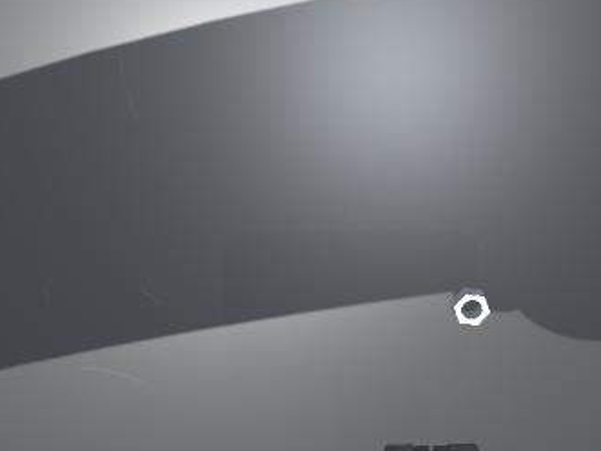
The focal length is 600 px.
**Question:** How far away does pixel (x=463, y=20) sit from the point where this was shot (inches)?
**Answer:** Around 6.1 inches

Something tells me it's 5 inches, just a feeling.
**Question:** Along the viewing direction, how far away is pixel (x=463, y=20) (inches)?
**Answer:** Around 6.1 inches

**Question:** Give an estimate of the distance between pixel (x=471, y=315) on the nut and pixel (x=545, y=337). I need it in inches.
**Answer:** Around 1 inch

